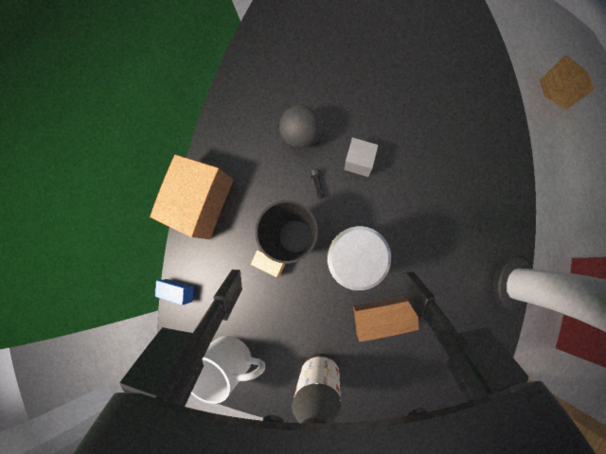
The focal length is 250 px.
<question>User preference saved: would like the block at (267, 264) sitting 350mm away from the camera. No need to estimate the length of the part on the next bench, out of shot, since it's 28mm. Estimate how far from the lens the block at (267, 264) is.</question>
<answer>roughly 353mm</answer>
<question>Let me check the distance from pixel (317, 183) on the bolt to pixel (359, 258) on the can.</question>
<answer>roughly 162mm</answer>
